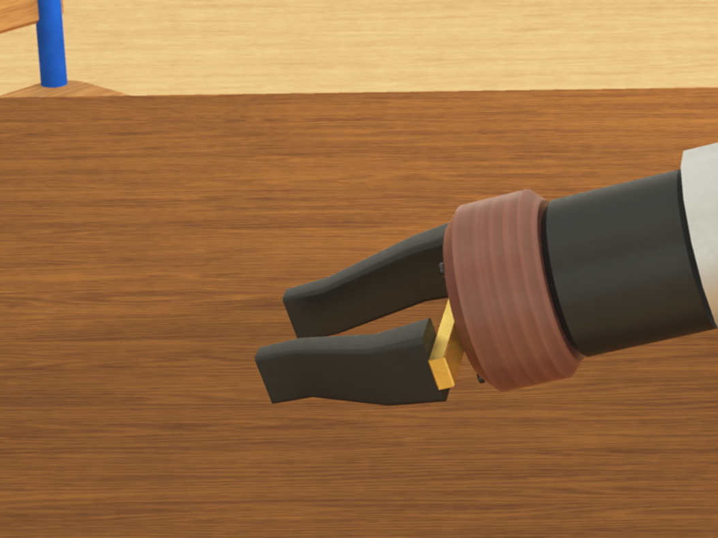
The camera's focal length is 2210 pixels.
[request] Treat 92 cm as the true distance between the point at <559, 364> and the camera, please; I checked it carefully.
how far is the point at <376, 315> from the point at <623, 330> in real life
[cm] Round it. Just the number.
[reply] 13
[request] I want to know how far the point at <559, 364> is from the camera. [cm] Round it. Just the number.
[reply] 92
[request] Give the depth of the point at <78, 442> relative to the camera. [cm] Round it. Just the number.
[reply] 138
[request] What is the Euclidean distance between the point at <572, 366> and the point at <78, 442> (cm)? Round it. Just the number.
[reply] 52
